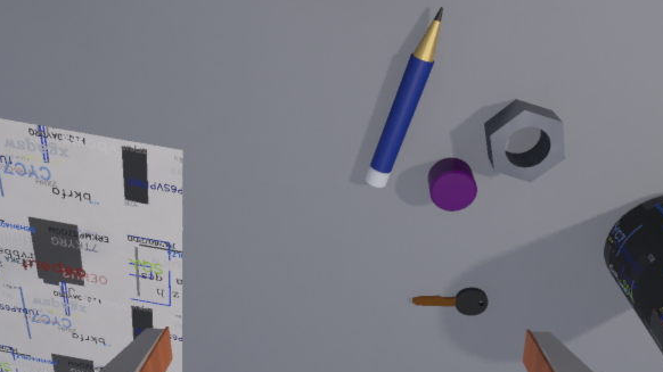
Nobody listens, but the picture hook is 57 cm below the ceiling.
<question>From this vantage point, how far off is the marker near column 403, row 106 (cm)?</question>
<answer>28 cm</answer>
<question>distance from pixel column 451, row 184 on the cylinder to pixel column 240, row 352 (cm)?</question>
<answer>22 cm</answer>
